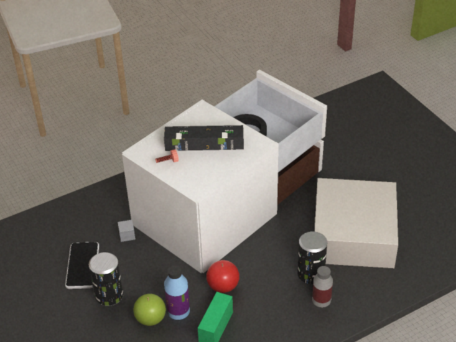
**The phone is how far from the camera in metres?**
2.2 m

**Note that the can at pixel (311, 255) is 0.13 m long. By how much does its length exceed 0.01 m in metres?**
0.12 m

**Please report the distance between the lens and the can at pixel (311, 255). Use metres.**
2.08 m

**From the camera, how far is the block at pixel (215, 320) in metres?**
2 m

